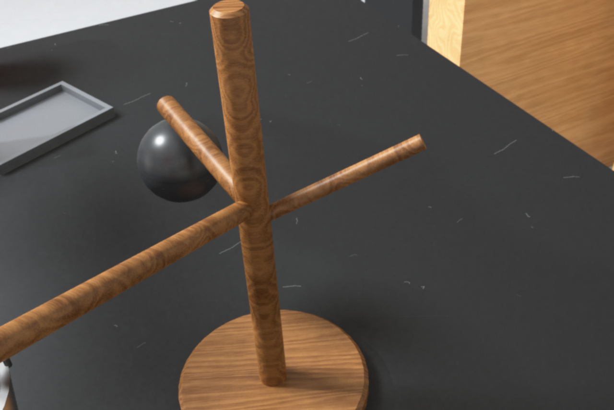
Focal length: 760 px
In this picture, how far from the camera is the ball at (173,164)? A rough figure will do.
48 centimetres

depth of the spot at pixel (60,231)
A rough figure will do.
67 centimetres

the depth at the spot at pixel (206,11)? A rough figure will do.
103 centimetres

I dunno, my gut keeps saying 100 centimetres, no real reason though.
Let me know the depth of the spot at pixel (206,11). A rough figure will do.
103 centimetres

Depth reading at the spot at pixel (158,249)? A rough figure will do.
35 centimetres

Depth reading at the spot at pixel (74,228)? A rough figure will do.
67 centimetres

